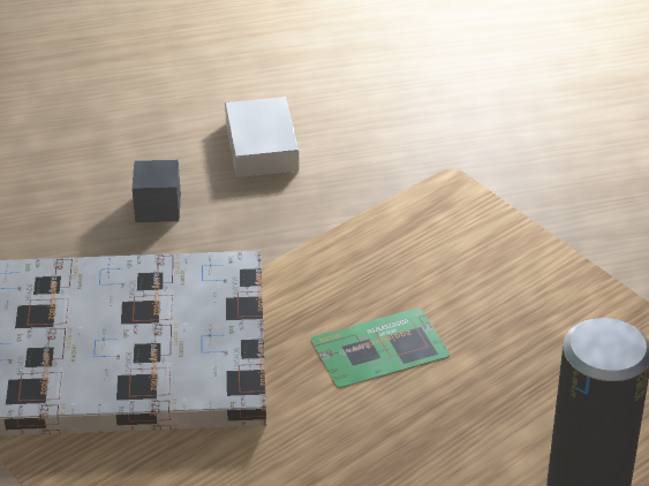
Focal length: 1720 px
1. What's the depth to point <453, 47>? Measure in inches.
59
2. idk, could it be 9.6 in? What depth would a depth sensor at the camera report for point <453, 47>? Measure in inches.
59
